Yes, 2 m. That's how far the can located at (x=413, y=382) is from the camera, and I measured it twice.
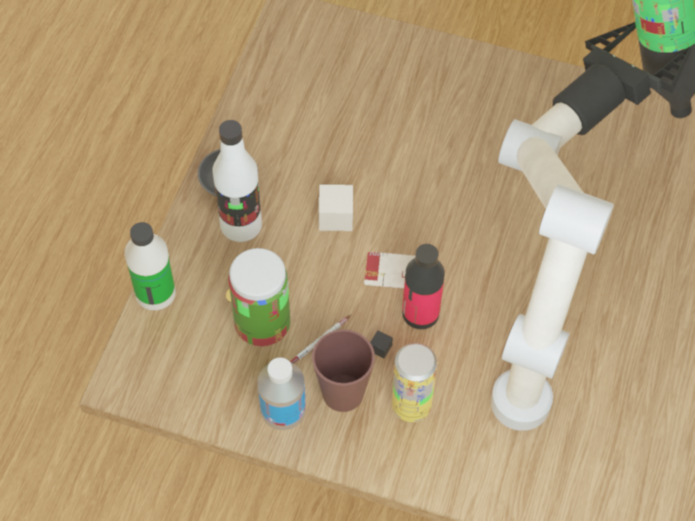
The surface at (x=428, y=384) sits 2 m from the camera.
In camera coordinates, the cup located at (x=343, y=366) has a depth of 2.1 m.
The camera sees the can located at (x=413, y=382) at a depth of 2 m.
